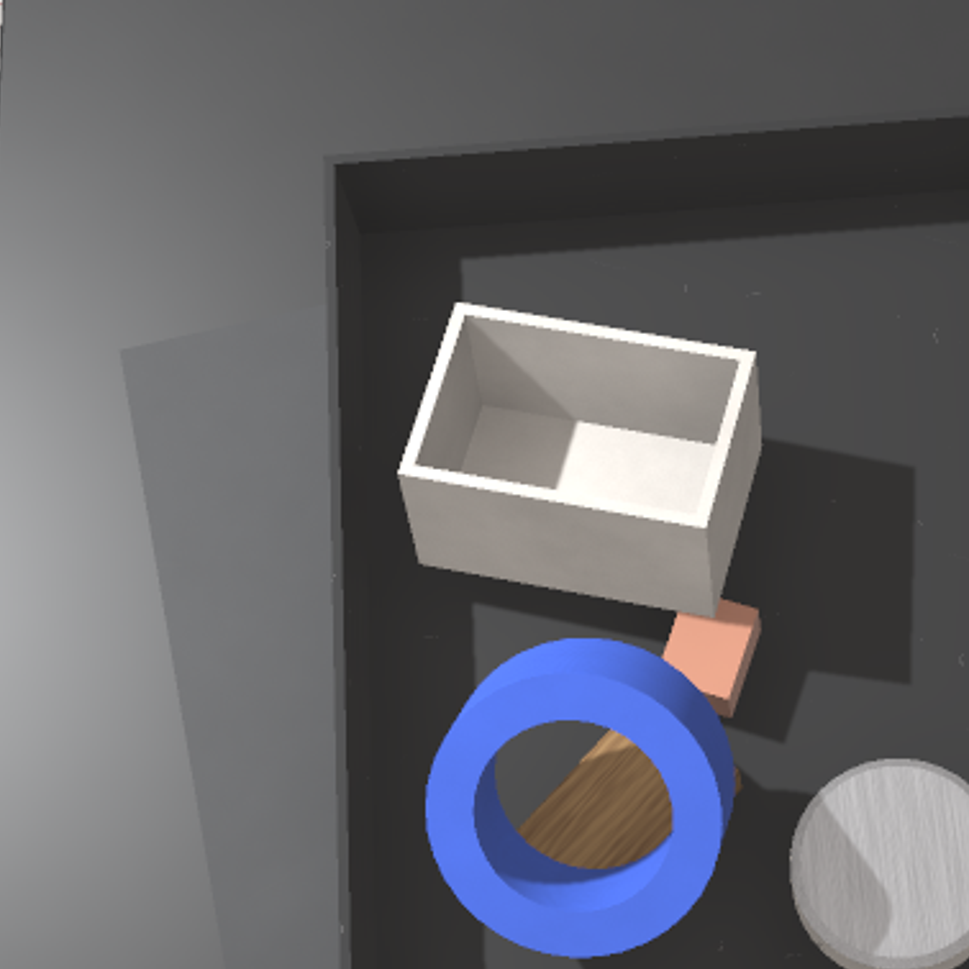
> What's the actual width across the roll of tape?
Approximately 11cm
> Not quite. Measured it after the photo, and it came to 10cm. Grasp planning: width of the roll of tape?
10cm
